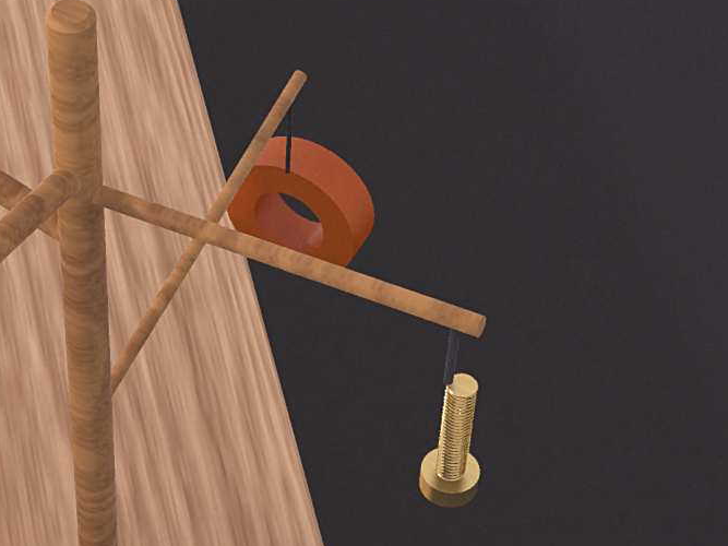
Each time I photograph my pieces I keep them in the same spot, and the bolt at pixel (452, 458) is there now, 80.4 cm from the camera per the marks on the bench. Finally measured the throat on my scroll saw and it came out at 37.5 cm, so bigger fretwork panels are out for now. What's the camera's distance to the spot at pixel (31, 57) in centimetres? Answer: The camera is 155.5 cm from the spot at pixel (31, 57).
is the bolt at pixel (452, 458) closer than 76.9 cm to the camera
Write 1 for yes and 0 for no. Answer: 0
